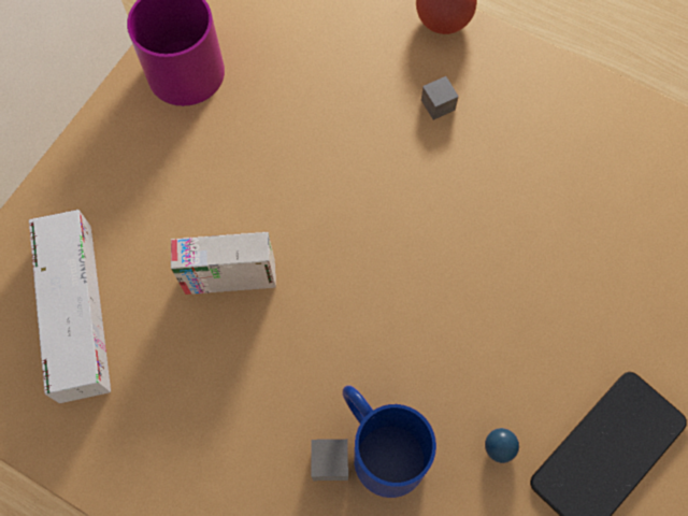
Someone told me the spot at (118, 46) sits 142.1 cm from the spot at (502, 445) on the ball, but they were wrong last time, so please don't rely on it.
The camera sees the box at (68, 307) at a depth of 77.3 cm.
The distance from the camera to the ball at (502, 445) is 73.6 cm.
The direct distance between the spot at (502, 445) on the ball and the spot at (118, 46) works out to 107.4 cm.
